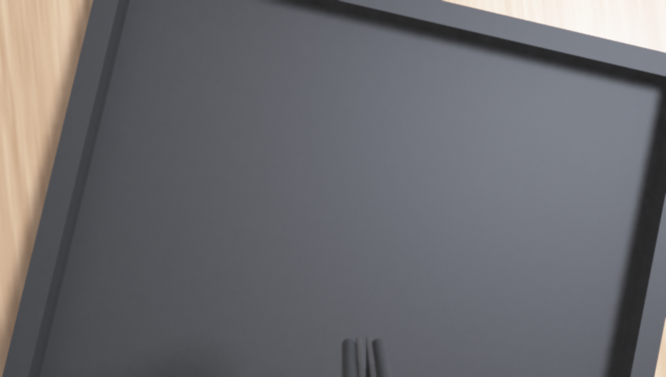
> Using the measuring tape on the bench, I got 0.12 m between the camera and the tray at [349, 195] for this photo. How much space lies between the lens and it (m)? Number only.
0.12
